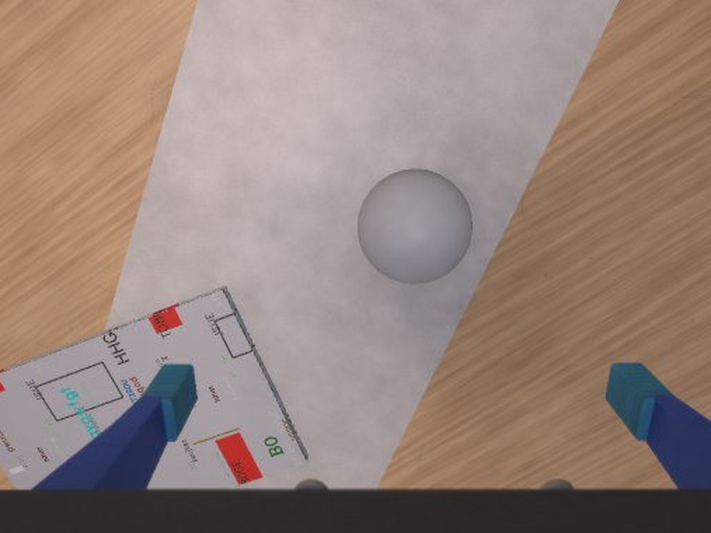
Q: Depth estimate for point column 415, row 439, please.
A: About 38.6 centimeters from the camera.
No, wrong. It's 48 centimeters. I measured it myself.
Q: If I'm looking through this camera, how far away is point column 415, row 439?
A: The camera is 48 centimeters from point column 415, row 439.
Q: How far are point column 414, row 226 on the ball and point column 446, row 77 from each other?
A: It comes to 12.9 centimeters.
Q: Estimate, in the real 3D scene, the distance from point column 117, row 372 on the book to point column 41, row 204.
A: 15.2 centimeters
